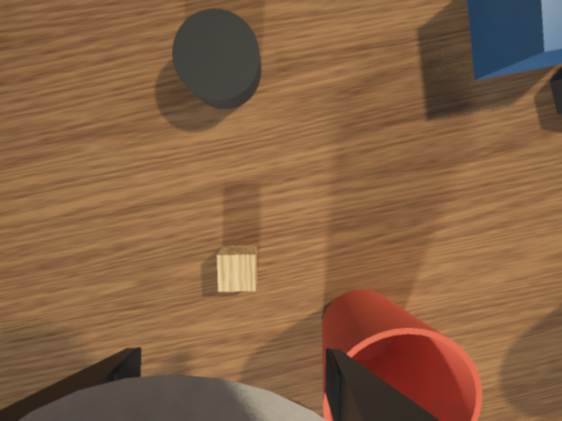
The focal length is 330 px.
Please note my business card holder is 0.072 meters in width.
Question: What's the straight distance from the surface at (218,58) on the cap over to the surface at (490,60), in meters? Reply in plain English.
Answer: From the surface at (218,58) on the cap to the surface at (490,60) it is 0.163 m.

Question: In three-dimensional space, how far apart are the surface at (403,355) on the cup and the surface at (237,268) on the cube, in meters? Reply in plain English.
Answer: In the real scene, the surface at (403,355) on the cup and the surface at (237,268) on the cube are separated by 0.127 m, point to point.

